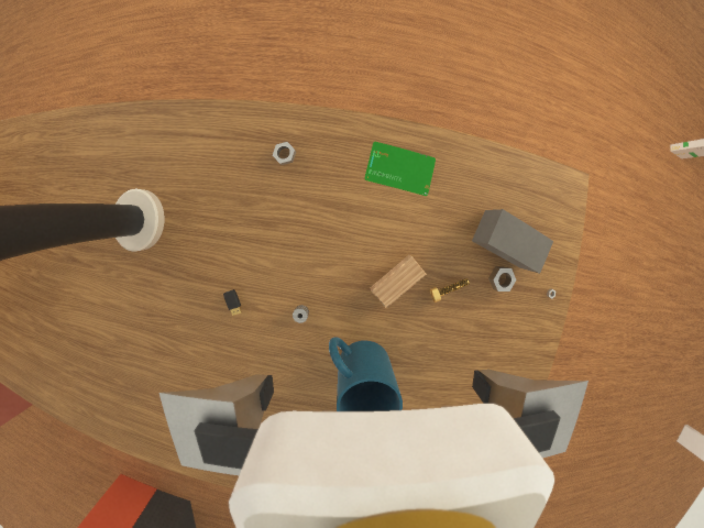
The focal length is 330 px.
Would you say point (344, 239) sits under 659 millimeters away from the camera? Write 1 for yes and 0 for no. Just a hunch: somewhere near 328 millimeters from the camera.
1

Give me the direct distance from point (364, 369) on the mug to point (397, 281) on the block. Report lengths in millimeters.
Straight-line distance, point (364, 369) on the mug to point (397, 281) on the block: 118 millimeters.

